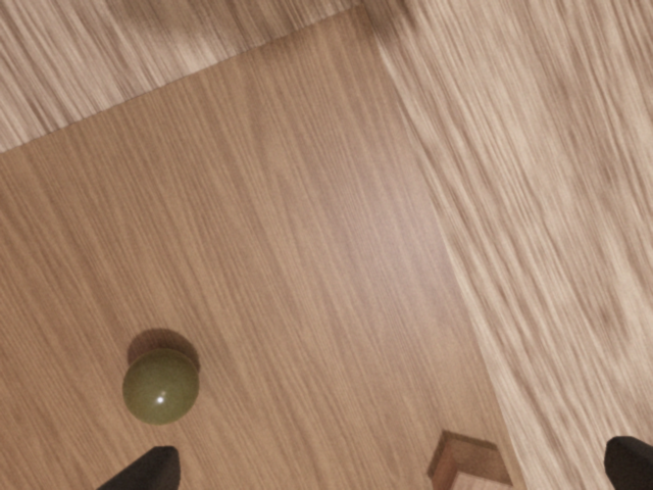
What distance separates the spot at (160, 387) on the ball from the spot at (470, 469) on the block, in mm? Approx. 190 millimeters.
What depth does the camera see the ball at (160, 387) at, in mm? Approx. 312 millimeters.
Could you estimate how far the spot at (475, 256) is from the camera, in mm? Approx. 328 millimeters.
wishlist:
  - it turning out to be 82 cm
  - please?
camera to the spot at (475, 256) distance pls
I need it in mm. Approx. 328 millimeters.
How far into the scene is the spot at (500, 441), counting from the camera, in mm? Approx. 359 millimeters.
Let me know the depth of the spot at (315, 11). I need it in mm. Approx. 296 millimeters.
